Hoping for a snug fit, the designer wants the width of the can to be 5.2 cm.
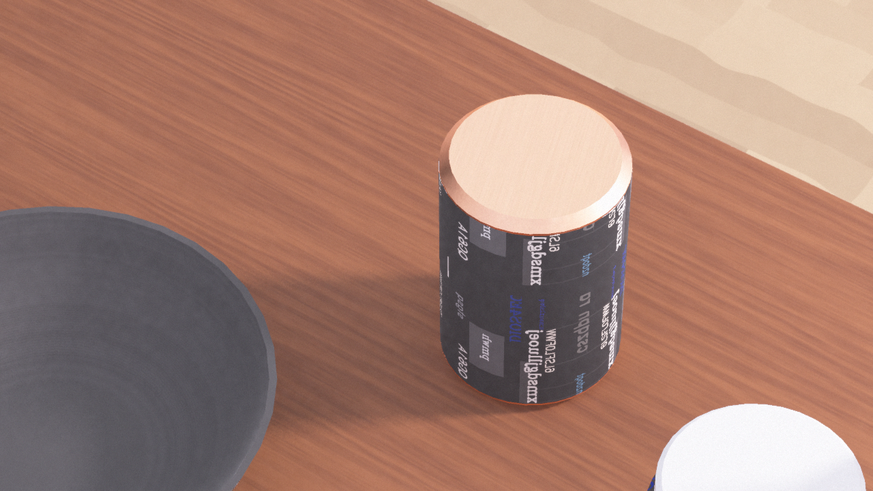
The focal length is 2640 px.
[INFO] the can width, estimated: 7.2 cm
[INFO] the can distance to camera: 98.8 cm
